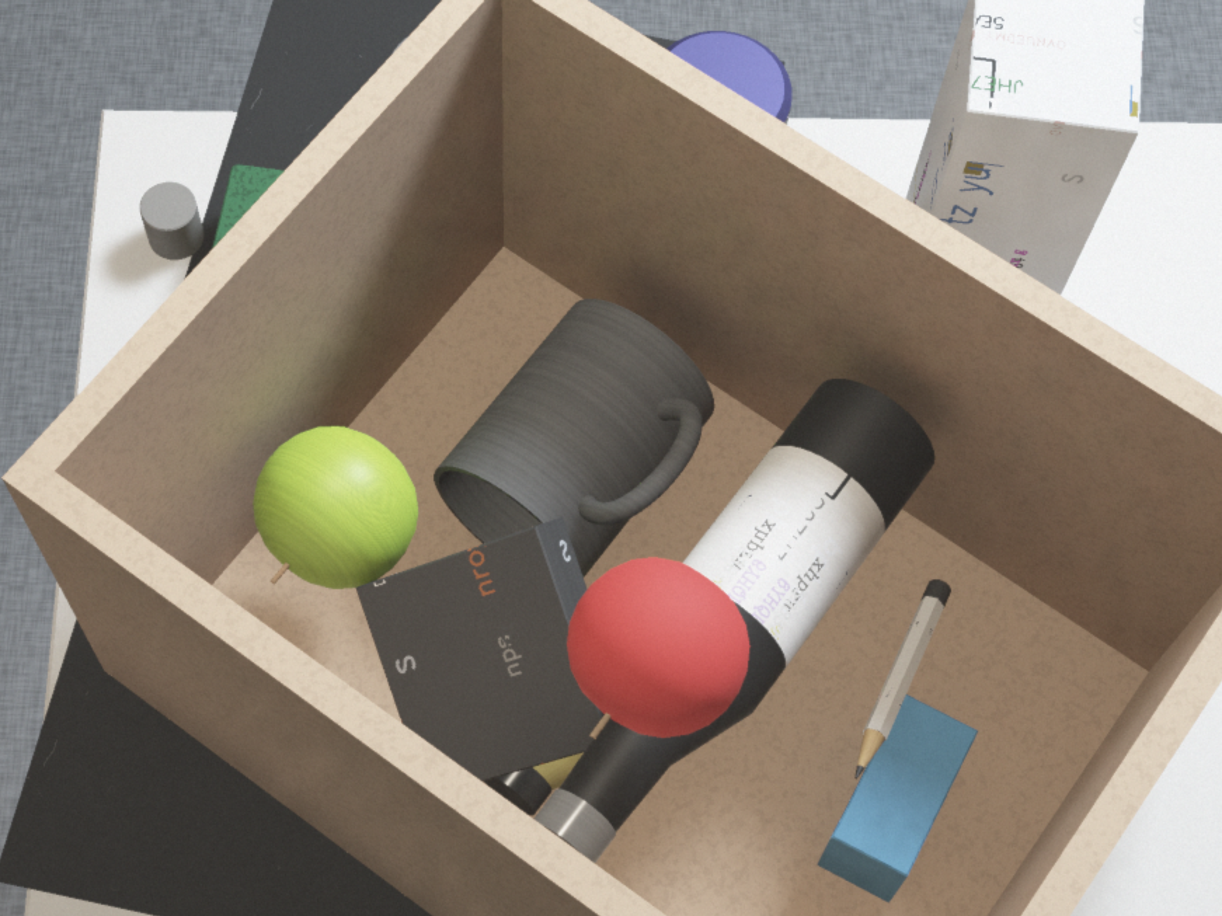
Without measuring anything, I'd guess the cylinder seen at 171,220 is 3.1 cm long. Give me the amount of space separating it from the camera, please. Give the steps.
Real size ≈ 3.8 cm
Opposite edges: (161, 182), (182, 258)
Size in the image = √((182 - 161)² + (258 - 182)²) = 79 px
Focal length ≈ 2200 px
Distance from the camera = focal length · real size / size in the image = 2200 · 3.8 / 79 = 105.8 cm
